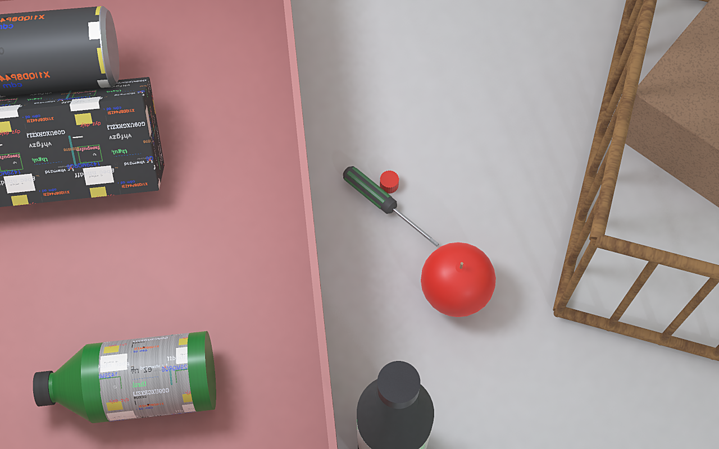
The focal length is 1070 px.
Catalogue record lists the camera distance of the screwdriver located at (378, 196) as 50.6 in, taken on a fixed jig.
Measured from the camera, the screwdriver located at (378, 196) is 50.6 in away.
